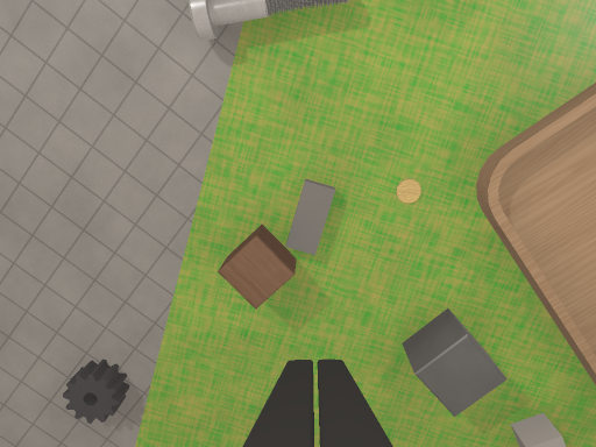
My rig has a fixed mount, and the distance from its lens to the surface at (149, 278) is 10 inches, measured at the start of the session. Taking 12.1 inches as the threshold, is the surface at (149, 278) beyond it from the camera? no
